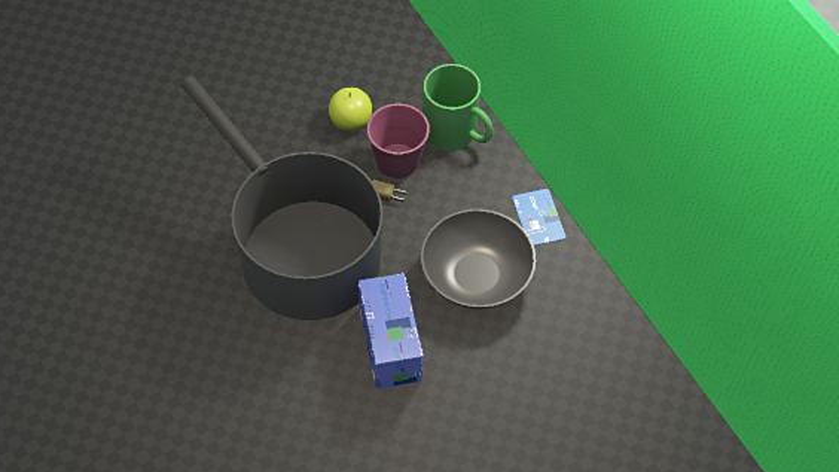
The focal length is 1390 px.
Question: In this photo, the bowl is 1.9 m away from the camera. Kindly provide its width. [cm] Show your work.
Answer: Distance = 190.0 cm, as given
Edges: (421, 259), (534, 259)
Span in the image = 534 - 421 = 113 px
True span = distance × span in the image / focal length = 190.0 × 113 / 1390 = 15.4 cm
